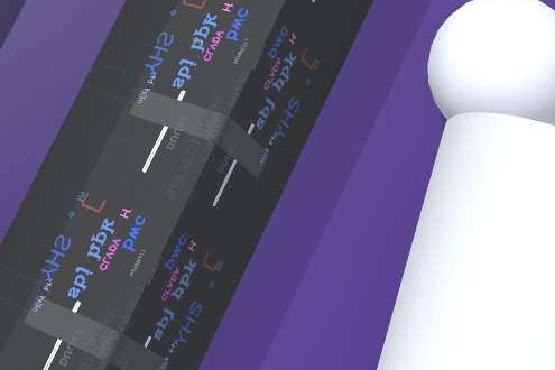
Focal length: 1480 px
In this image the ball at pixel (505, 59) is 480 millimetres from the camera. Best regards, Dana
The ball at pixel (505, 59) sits 480 millimetres from the camera.
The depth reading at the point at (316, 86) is 488 millimetres.
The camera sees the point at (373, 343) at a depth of 512 millimetres.
